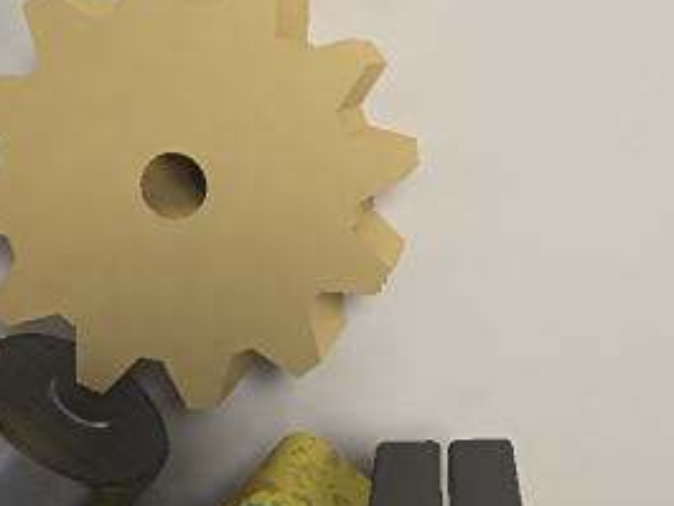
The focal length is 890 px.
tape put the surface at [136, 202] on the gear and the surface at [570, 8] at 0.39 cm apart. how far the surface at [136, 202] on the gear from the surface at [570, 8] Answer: I think there's been a mix-up: it looks like 5.9 cm, not 0.39 cm.
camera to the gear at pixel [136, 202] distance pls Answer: About 10.9 cm.
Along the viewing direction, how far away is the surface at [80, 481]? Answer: About 10.9 cm.
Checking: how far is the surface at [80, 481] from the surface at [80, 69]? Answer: About 4.7 cm.
